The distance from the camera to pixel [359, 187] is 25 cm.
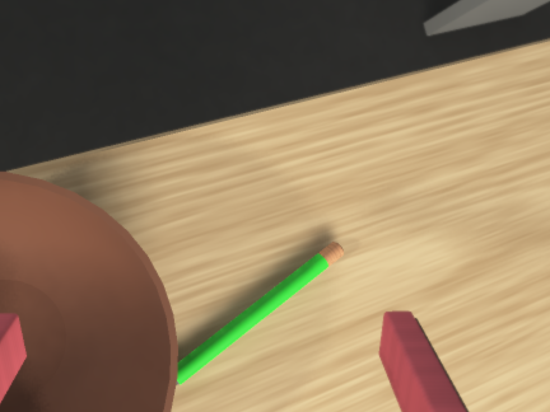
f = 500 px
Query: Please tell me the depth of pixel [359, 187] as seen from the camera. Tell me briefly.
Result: Using the given value, 25 cm.
